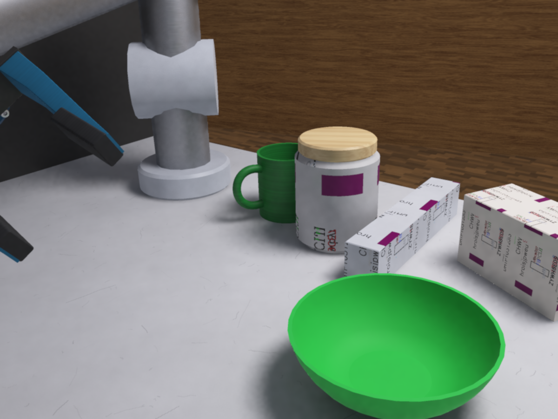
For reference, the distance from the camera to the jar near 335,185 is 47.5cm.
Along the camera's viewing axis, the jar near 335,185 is 47.5cm out.
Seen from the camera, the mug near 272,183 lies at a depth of 55.4cm.
